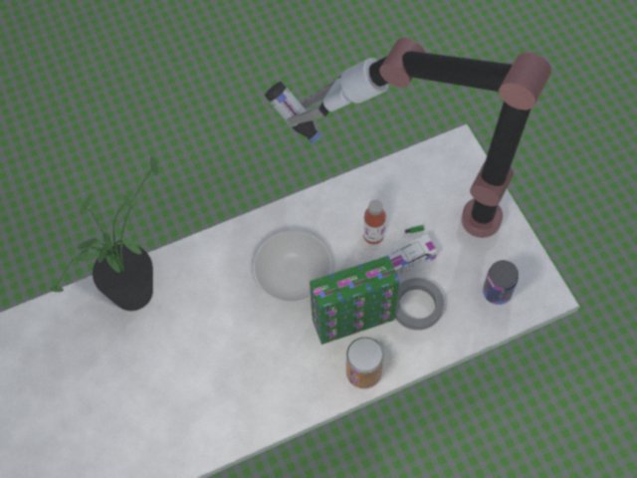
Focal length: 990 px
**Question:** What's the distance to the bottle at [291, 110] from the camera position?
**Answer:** ~2.16 m.

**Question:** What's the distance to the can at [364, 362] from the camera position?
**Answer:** ~1.92 m.

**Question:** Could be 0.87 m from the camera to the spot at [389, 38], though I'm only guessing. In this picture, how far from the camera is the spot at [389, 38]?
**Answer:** ~3.36 m.

